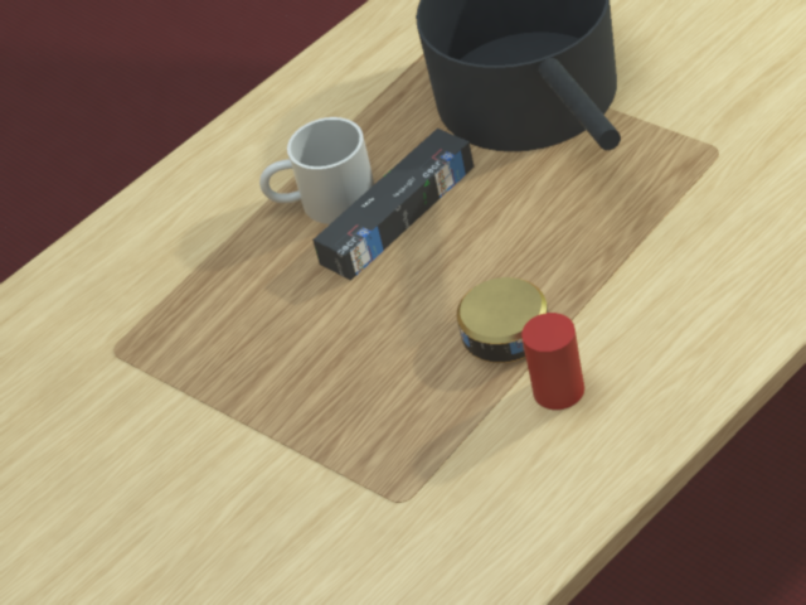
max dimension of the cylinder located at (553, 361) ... 0.09 meters
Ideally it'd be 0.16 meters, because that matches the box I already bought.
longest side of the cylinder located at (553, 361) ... 0.09 meters
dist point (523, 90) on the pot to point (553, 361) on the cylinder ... 0.36 meters
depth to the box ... 1.98 meters
